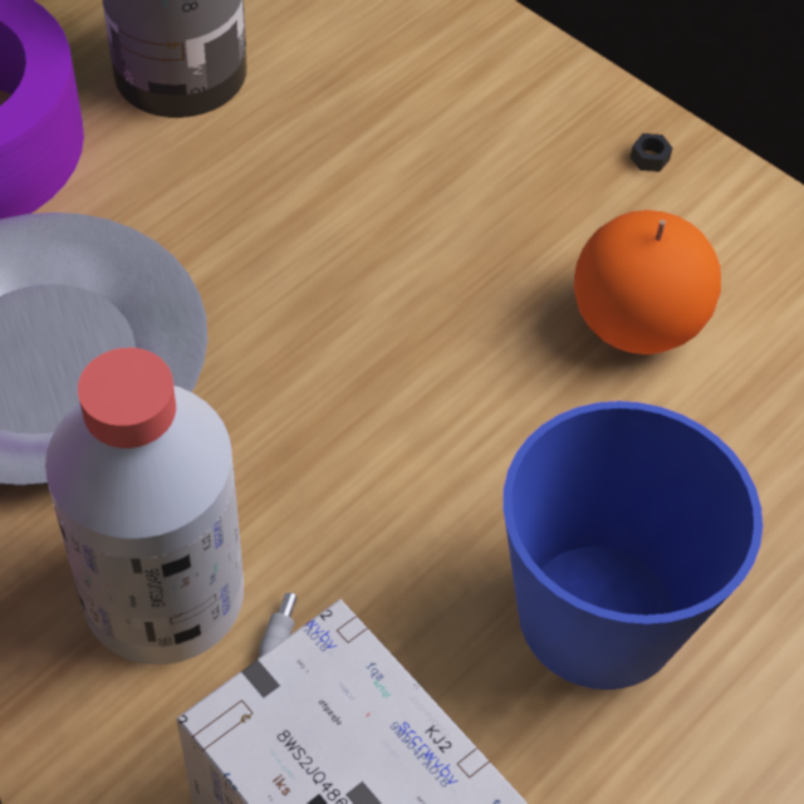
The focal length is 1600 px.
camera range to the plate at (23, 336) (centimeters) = 68
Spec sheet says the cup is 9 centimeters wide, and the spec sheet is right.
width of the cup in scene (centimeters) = 9
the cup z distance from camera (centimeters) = 64
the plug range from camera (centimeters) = 63
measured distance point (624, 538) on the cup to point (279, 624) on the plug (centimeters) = 14
